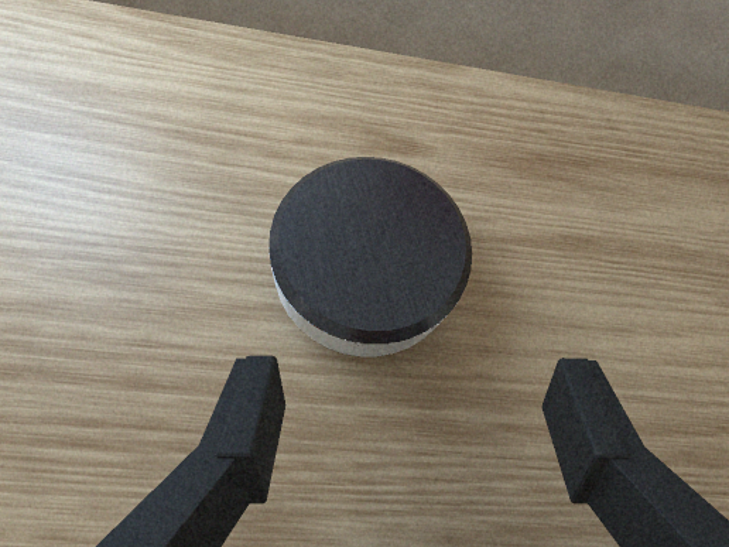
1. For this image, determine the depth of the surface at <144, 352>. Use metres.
Approximately 0.2 meters
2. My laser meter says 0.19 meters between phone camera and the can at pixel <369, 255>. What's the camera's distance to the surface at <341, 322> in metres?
Approximately 0.179 meters
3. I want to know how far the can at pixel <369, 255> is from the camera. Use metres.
0.19 meters
